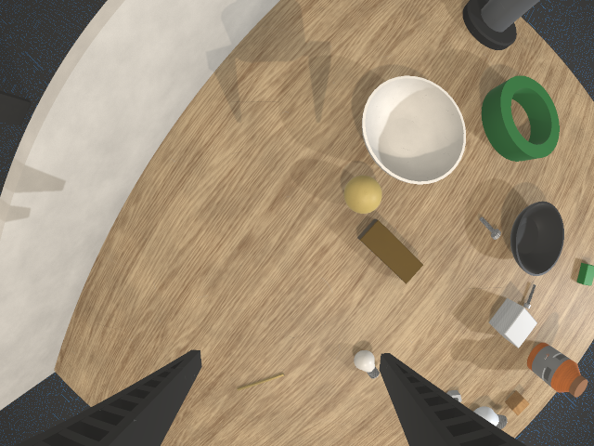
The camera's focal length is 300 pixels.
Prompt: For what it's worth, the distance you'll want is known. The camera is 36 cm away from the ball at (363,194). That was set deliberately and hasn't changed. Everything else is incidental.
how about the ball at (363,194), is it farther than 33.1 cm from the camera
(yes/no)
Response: yes

